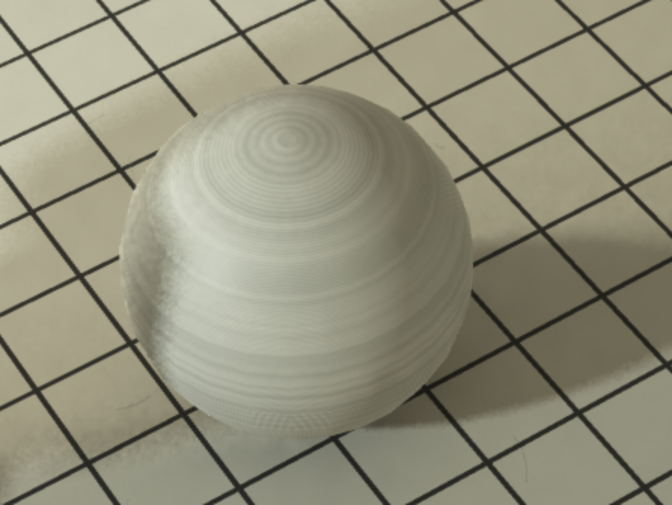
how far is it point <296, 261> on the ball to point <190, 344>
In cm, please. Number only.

2.6

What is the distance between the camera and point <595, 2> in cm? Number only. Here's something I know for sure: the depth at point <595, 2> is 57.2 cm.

57.2

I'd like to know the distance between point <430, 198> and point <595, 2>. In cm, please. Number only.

12.7

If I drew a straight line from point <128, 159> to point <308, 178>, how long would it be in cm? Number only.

10.3

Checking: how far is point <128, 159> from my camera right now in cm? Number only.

54.6

